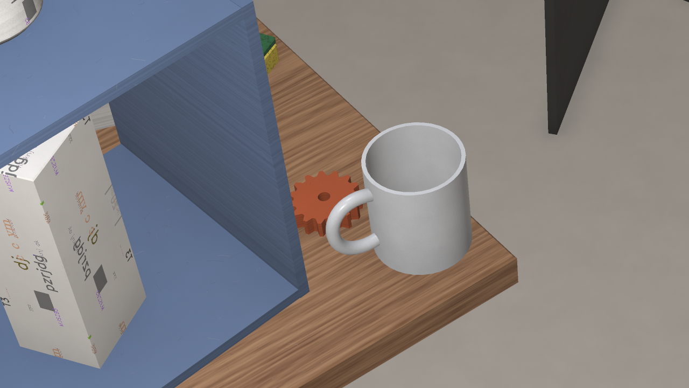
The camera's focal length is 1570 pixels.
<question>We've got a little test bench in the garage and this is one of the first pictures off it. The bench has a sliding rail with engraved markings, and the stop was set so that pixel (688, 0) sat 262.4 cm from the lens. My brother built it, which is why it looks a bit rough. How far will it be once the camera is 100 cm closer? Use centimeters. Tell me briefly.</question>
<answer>Going by the figure you gave, it's 162.4 cm.</answer>
